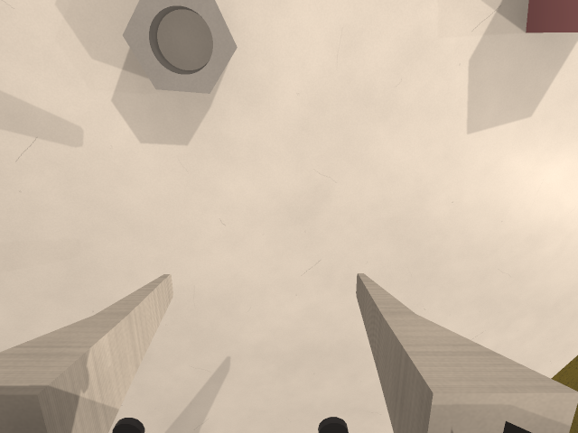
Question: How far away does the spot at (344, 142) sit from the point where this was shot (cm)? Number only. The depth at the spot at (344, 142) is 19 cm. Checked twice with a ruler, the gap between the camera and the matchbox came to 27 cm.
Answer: 19

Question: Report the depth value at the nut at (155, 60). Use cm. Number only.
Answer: 14

